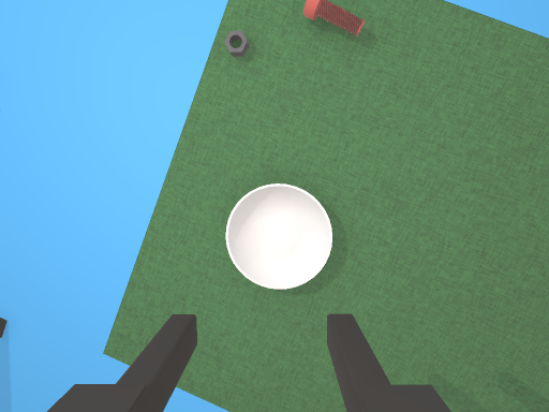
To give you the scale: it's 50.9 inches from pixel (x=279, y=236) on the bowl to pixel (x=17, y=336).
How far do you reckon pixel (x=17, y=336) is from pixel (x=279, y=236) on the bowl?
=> I get 50.9 inches.
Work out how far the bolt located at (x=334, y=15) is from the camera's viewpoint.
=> It's 12 inches away.
